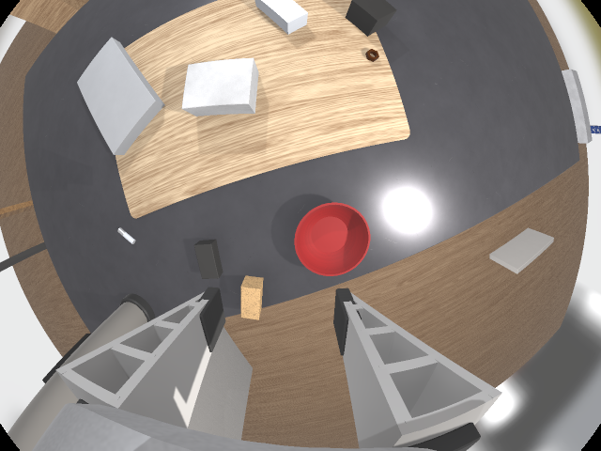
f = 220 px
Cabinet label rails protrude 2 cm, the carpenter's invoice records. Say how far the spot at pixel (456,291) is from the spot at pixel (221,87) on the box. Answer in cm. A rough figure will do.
197
